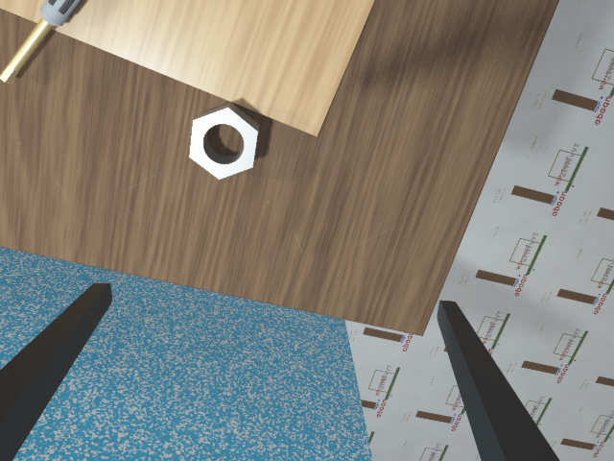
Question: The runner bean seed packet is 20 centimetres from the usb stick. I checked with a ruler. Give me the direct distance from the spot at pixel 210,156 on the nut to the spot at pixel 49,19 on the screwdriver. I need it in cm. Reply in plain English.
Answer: Looks like 11 centimetres.

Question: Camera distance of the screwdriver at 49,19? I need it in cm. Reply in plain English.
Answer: Somewhere near 29 centimetres.

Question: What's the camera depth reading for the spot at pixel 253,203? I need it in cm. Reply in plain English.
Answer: Looks like 35 centimetres.

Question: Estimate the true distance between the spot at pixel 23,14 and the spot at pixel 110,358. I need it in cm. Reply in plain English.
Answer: Approximately 32 centimetres.

